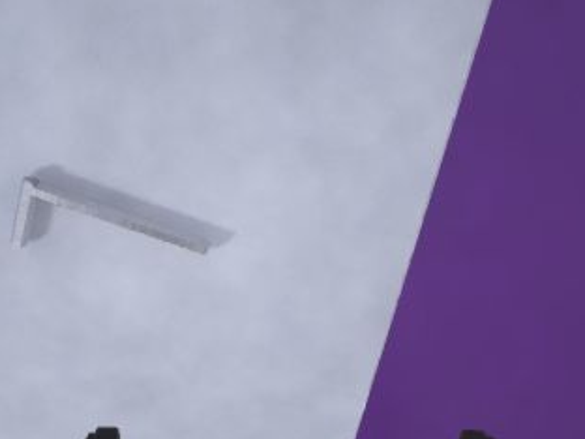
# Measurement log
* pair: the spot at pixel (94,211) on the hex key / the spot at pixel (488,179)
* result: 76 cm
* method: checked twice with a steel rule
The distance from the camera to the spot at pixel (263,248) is 17 cm.
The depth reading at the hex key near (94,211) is 15 cm.
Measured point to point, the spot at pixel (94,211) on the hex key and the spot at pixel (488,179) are 76 cm apart.
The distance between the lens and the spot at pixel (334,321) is 18 cm.
